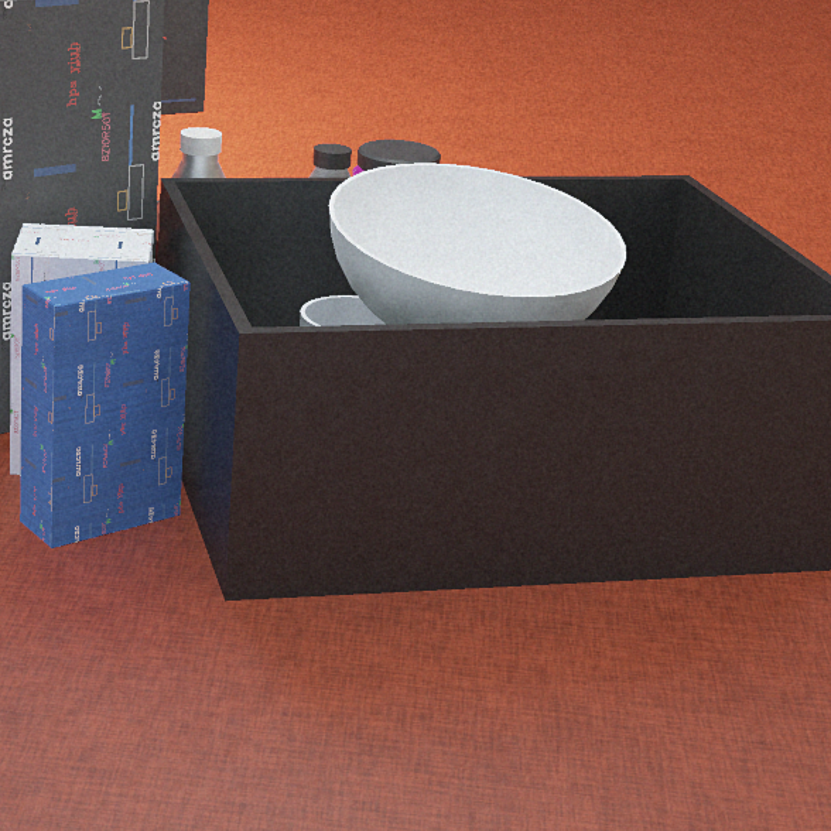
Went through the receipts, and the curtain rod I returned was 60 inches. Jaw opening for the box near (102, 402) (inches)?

4 inches or so.

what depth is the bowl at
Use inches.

About 51 inches from the camera.

